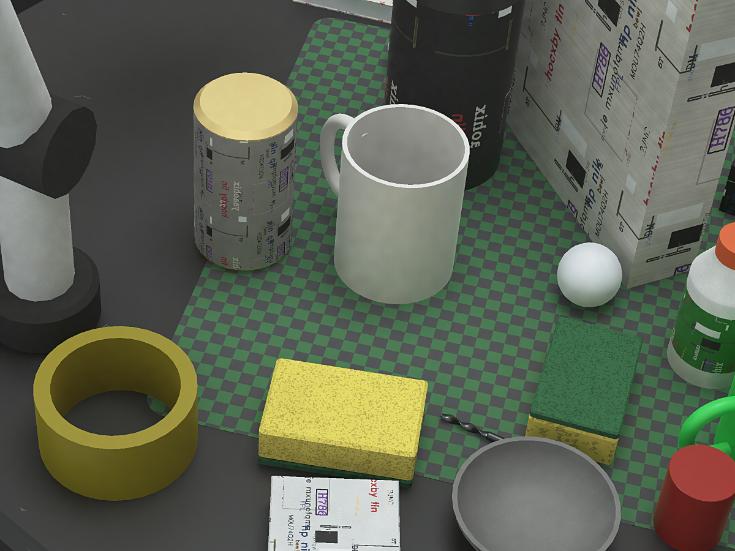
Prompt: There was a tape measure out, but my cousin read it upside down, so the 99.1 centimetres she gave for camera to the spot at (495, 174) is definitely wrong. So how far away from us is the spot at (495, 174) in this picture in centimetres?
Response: around 122.5 centimeters

